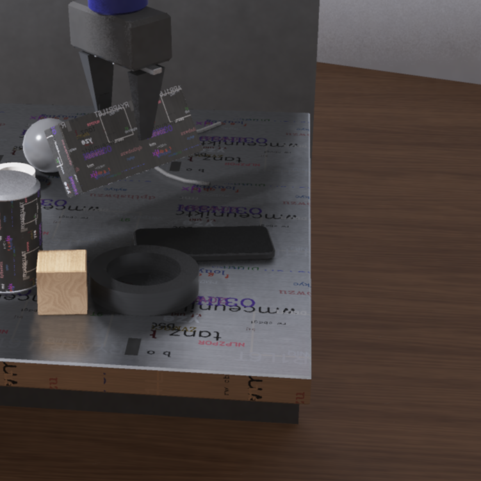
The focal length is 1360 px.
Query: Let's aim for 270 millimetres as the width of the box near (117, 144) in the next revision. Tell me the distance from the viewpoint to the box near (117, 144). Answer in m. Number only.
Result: 1.52
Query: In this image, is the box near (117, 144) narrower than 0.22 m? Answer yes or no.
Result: Yes.
